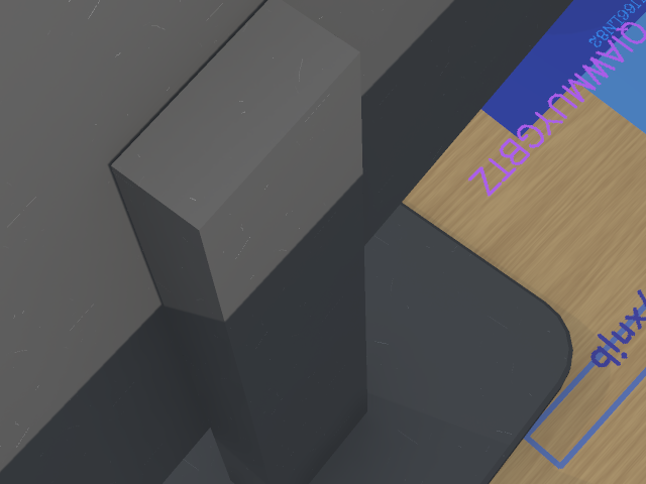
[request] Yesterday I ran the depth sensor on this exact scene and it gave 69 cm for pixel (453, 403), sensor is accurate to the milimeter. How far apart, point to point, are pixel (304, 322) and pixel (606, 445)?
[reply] 25 cm
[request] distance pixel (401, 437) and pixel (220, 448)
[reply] 10 cm
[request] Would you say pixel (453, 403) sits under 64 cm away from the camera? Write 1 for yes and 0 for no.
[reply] 0
